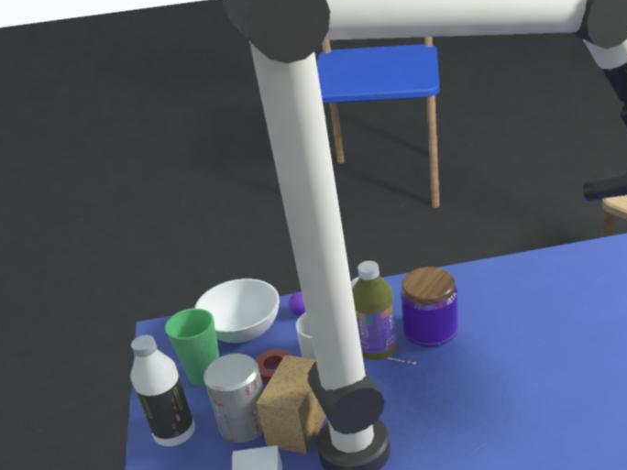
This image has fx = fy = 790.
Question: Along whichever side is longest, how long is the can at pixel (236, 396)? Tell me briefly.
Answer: About 4.9 inches, I think.

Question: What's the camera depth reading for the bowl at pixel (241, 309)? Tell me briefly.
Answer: 53 inches or so.

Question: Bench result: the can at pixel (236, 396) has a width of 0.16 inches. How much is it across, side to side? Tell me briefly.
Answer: It looks closer to 2.8 inches, so I'd double-check that 0.16 inches.

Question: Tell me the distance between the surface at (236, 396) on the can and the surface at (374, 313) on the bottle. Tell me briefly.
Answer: Somewhere around 9.6 inches.

